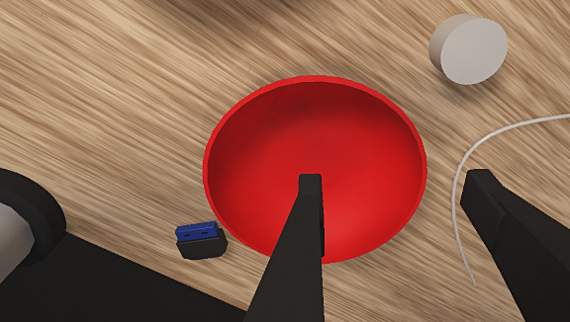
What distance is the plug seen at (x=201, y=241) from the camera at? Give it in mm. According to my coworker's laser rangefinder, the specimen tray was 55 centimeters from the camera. approximately 289 millimetres
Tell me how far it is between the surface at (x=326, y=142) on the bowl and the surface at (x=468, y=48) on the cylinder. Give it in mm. approximately 110 millimetres
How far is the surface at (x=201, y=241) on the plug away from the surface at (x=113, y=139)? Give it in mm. approximately 105 millimetres
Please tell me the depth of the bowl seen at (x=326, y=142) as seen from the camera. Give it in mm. approximately 243 millimetres
